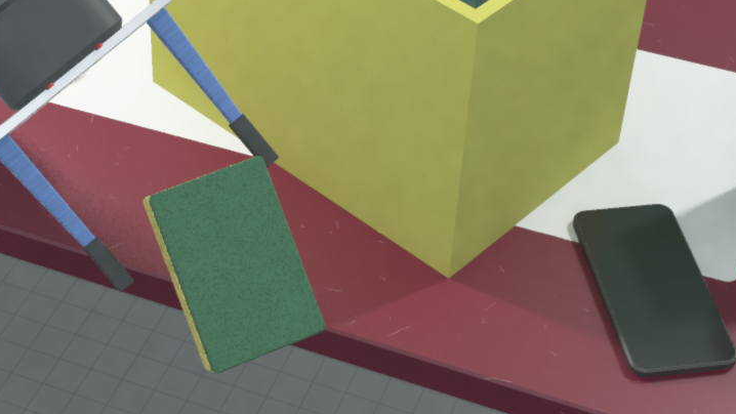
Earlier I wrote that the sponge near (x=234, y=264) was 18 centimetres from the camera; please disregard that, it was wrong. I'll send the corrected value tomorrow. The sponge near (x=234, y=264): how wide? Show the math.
Depth ≈ 91.2 cm
Edges: (174, 287), (294, 243)
Size in the image = √((294 − 174)² + (287 − 243)²) = 128 px
Focal length ≈ 1670 px
Actual size = depth × size in the image ÷ focal length = 91.2 × 128 ÷ 1670 = 7.0 cm
